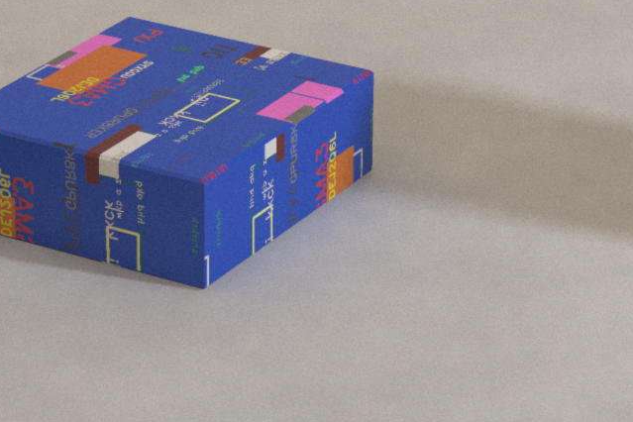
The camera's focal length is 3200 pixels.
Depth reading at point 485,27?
about 87.2 cm

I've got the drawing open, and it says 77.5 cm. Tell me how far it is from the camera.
77.5 cm

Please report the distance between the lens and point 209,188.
about 63.3 cm

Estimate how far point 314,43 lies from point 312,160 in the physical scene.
about 10 cm

